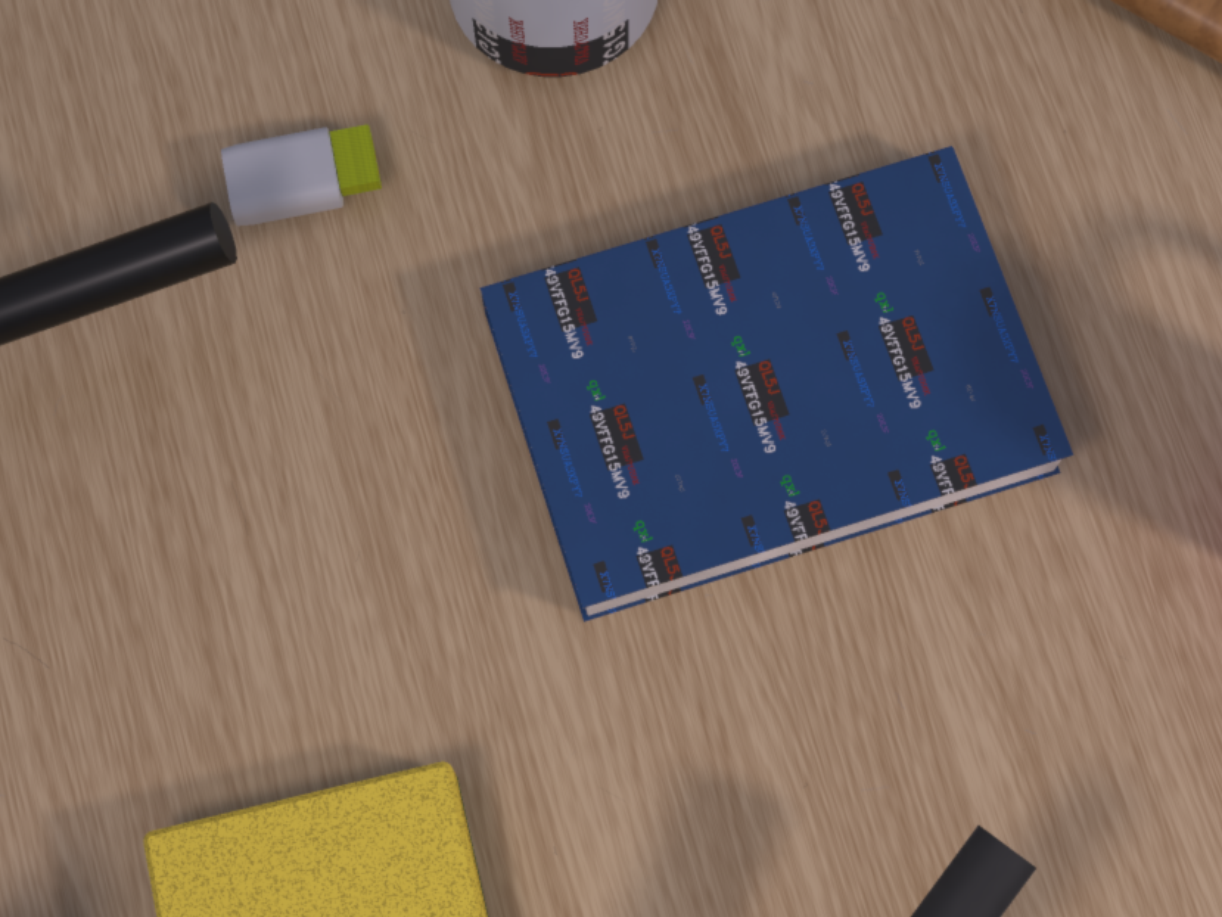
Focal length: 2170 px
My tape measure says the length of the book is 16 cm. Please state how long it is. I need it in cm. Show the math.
Actual size ≈ 16.0 cm, as given
There's nothing to calculate: the length is 16.0 cm.
